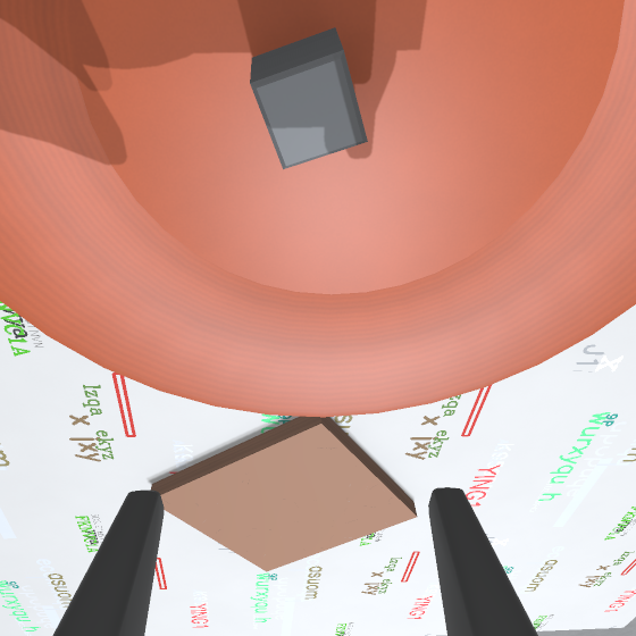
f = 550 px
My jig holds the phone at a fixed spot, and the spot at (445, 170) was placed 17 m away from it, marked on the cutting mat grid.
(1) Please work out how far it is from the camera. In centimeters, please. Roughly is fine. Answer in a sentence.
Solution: That 17 m doesn't fit this picture. I'd estimate 17 cm.
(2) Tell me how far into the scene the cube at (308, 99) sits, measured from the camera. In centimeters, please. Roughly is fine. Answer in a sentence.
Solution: It's about 13 cm away.
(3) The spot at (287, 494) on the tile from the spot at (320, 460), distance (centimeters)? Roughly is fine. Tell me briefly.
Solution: Roughly 3 cm.
